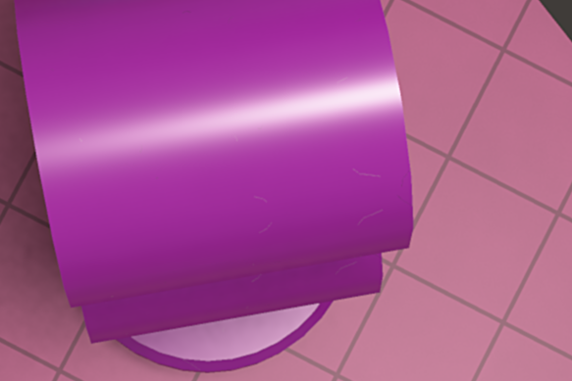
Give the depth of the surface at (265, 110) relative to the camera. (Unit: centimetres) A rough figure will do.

Maybe 54cm.

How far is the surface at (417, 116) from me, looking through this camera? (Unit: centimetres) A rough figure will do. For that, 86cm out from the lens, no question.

The depth is 86cm.

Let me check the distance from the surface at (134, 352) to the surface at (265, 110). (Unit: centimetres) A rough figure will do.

Straight line: 29cm.

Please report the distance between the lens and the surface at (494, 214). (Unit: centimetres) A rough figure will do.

That's 86cm.

